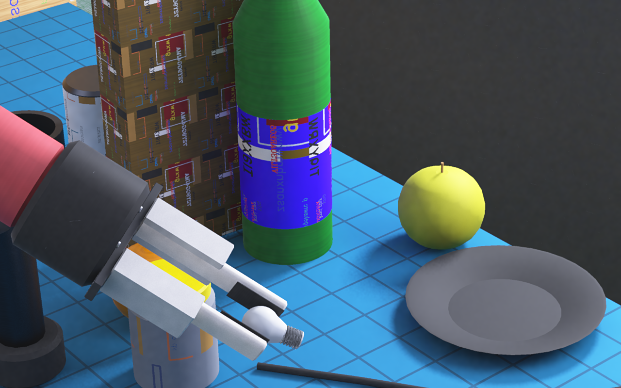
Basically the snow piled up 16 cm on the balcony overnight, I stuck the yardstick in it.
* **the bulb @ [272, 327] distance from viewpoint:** 103.5 cm
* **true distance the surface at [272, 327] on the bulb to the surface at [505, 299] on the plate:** 40.9 cm
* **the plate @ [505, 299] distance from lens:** 139 cm
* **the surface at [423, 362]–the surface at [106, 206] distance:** 41.8 cm
